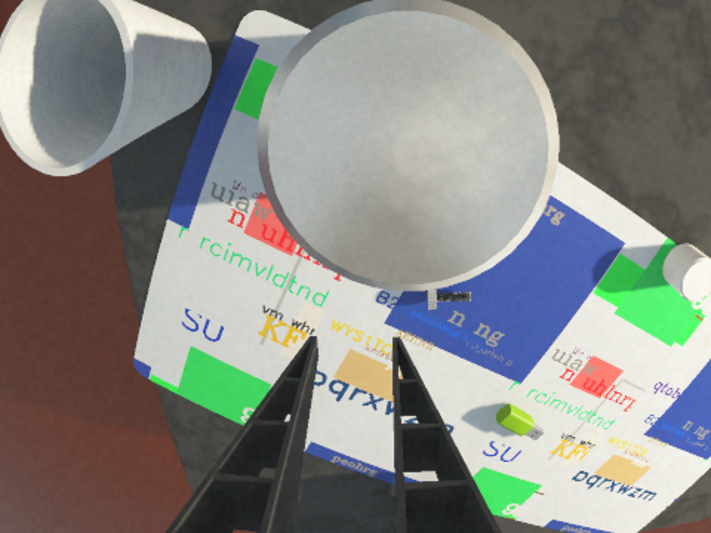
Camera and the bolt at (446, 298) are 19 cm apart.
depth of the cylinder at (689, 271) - 16 cm
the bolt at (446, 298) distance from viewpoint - 19 cm
